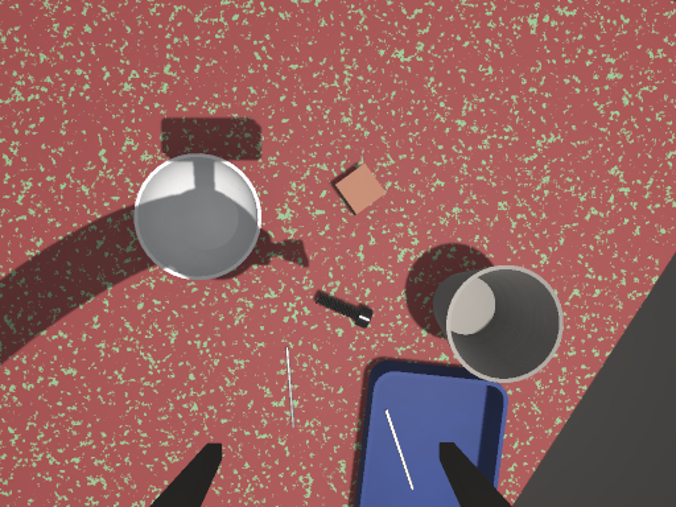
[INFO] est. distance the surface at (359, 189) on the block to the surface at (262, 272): 4.6 inches.
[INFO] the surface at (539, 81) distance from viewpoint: 17.9 inches.
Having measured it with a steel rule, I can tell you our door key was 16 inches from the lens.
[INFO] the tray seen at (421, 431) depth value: 18.1 inches.
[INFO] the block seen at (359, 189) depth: 16.6 inches.
